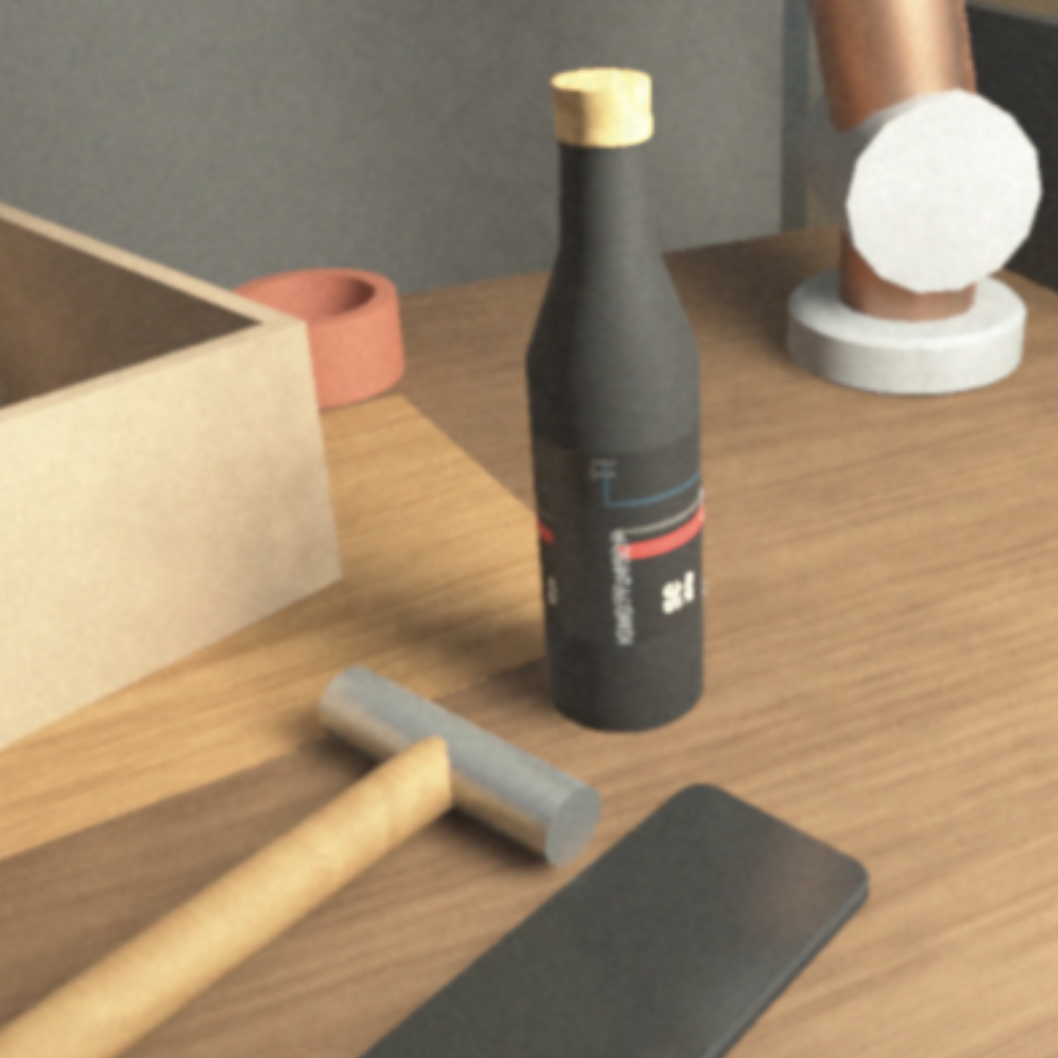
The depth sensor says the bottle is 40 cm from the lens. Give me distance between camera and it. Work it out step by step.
Distance from the camera ~ 40.0 cm (your figure)
So the depth is 40.0 cm.
